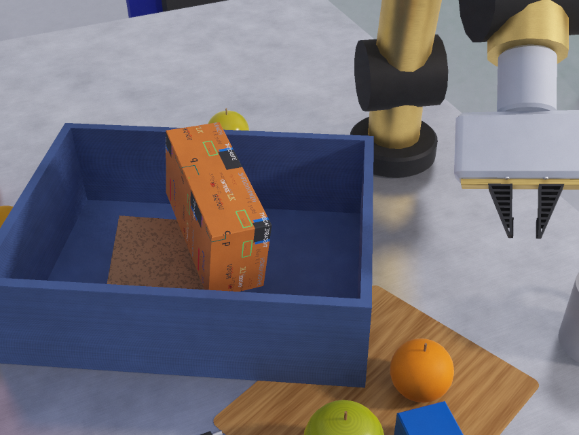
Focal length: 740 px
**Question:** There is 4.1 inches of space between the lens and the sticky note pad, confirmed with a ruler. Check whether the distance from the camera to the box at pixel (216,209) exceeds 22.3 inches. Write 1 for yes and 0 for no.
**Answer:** 1

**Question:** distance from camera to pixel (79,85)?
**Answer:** Maybe 50.9 inches.

